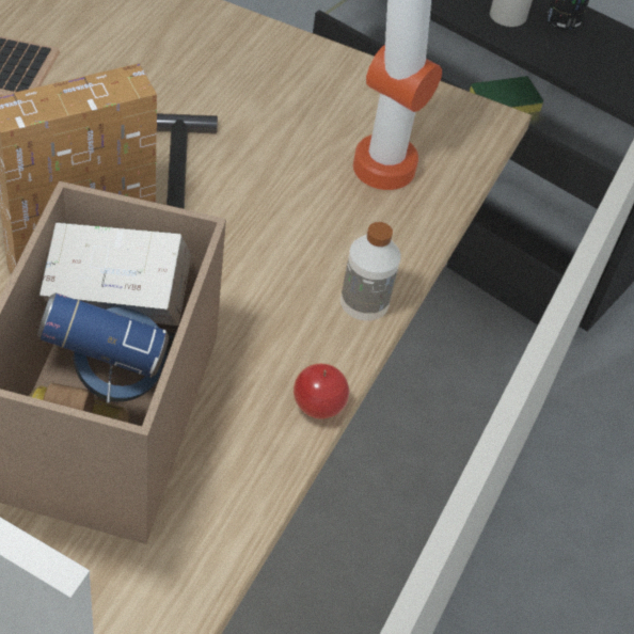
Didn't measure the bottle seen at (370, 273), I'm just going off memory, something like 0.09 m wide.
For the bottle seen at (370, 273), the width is 0.06 m.
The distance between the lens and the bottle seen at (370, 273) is 1.45 m.
